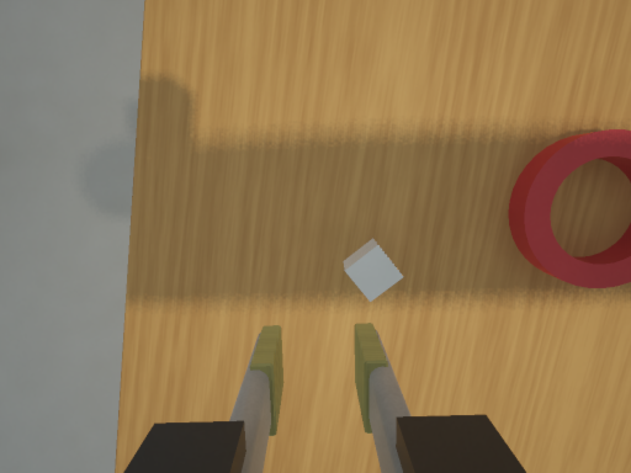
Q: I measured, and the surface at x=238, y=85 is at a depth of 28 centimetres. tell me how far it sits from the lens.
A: 28 centimetres.
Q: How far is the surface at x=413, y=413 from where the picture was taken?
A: Around 31.7 centimetres.
